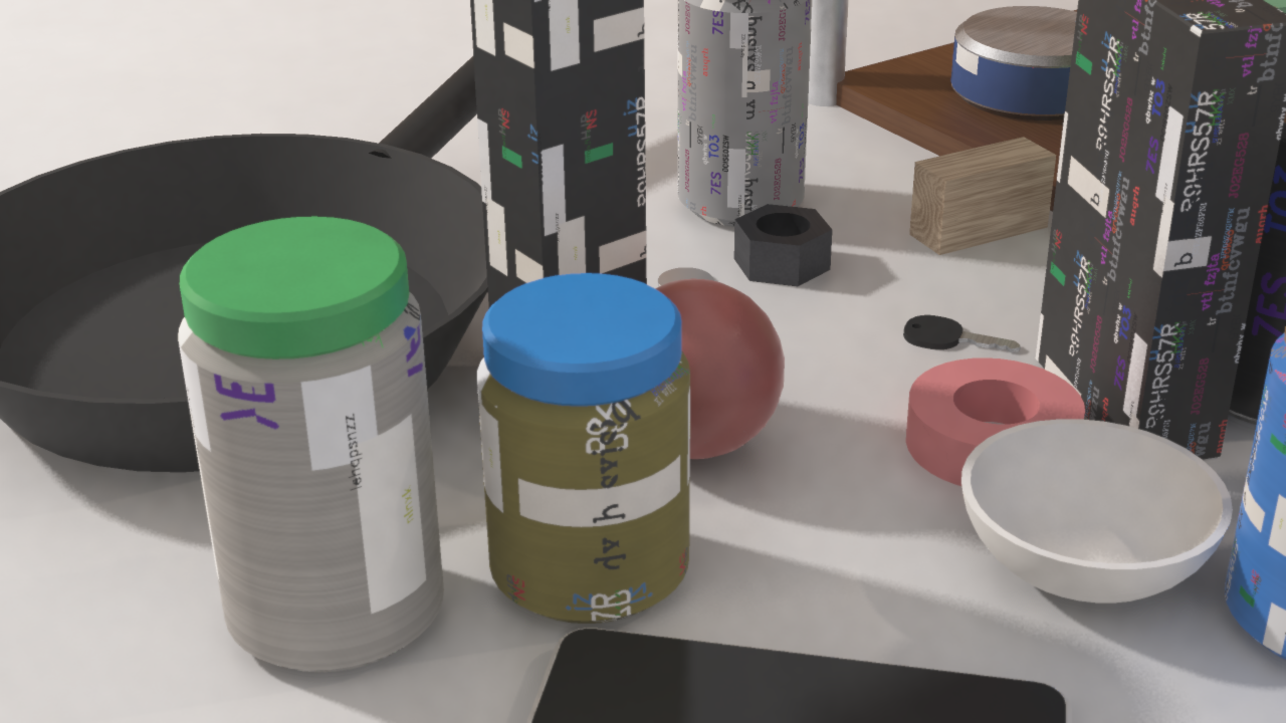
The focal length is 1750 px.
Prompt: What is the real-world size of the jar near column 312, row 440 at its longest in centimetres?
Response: 14.1 centimeters

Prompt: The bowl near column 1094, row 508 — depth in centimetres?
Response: 61.8 centimeters

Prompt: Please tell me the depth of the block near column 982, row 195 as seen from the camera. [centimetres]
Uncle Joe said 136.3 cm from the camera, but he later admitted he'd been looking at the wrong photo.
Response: 79.7 centimeters

